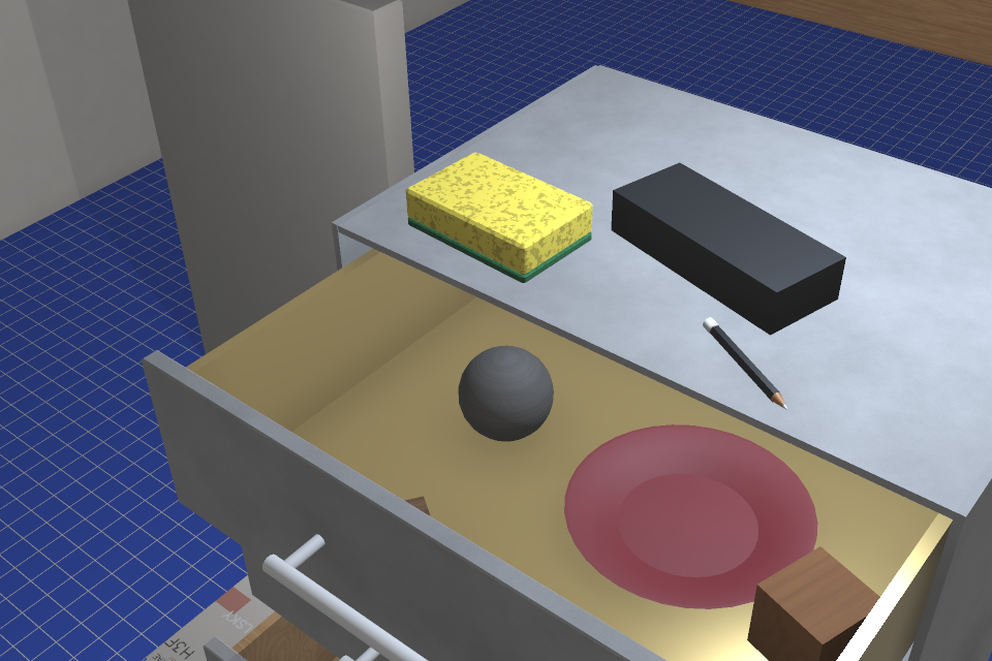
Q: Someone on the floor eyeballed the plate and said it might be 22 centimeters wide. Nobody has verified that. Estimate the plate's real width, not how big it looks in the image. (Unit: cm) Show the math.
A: Distance from the camera ~ 74.2 cm
Edge pixels: (565, 494), (815, 539)
Apparent size = sqrt((815 - 565)**2 + (539 - 494)**2) = 254 px
Focal length ~ 1170 px
Real size = distance from the camera * apparent size / focal length = 74.2 * 254 / 1170 = 16.1 cm
